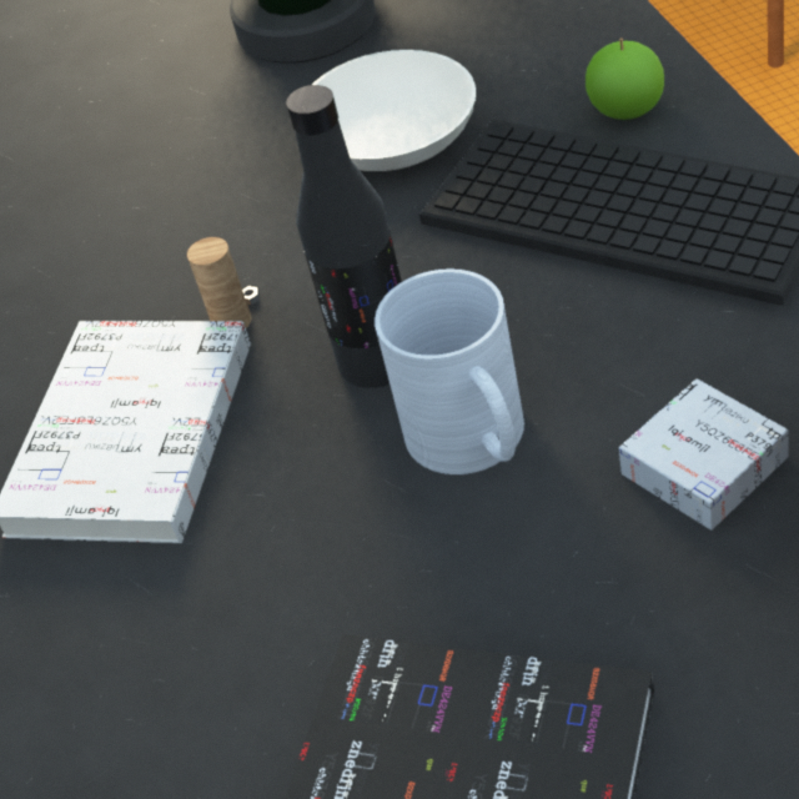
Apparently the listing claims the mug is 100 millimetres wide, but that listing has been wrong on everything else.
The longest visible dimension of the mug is 137 millimetres.
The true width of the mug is 80 millimetres.
